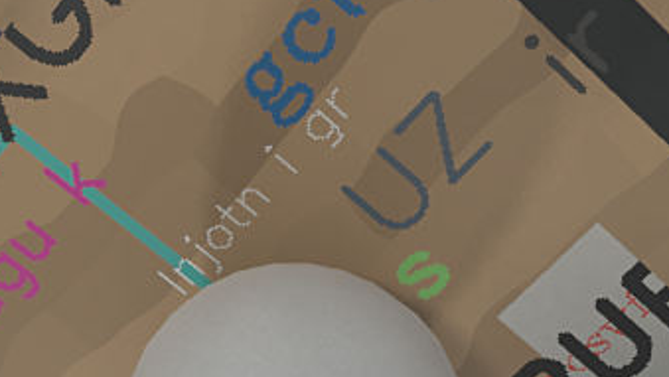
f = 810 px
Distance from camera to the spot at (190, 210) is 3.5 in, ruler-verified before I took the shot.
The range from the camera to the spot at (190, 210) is 3.5 in.
